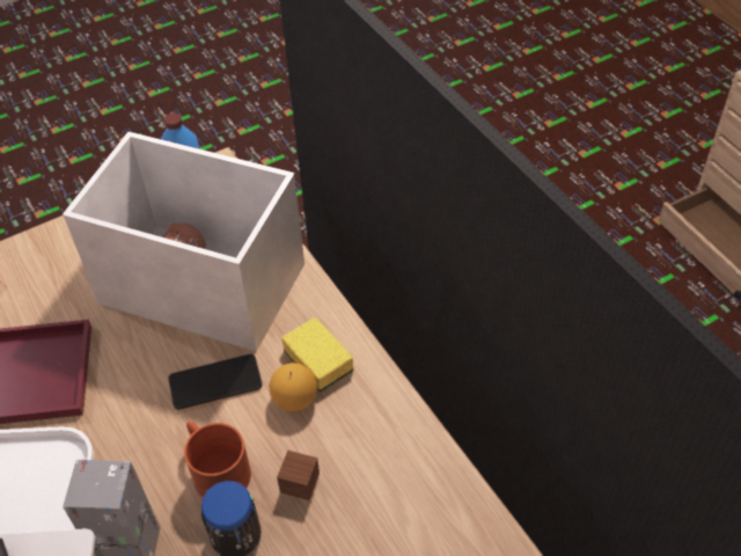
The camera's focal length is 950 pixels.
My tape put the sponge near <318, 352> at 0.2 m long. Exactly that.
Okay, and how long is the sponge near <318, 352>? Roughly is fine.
0.2 m.
